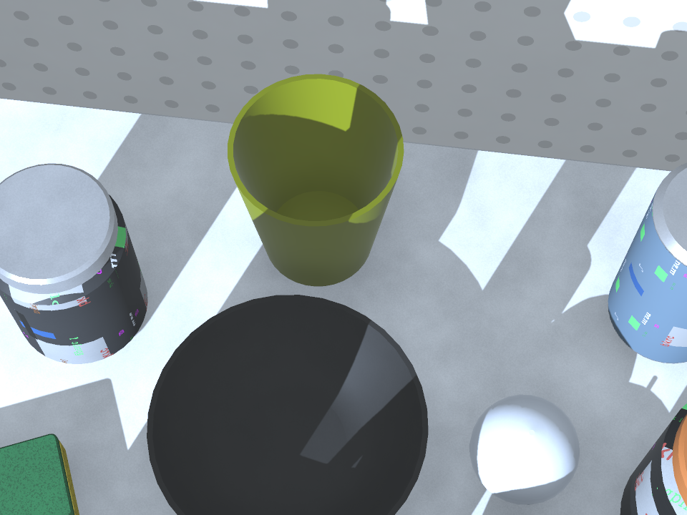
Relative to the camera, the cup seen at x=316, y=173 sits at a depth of 0.735 m.
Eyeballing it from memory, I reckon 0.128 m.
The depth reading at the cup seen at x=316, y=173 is 0.735 m.
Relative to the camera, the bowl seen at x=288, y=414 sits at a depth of 0.689 m.
